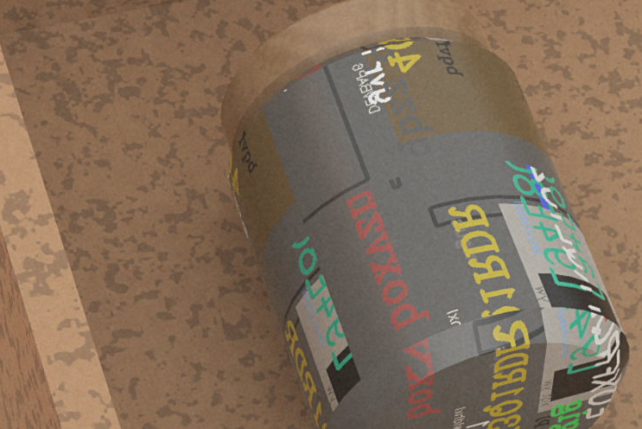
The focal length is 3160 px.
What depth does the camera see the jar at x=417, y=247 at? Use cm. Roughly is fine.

It's 75 centimetres away.

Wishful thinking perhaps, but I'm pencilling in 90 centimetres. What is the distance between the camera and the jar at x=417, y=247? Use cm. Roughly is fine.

75 centimetres from the camera.

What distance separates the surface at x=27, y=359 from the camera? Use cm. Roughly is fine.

Approximately 70 centimetres.

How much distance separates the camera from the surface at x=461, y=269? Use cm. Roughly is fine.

It's 75 centimetres away.

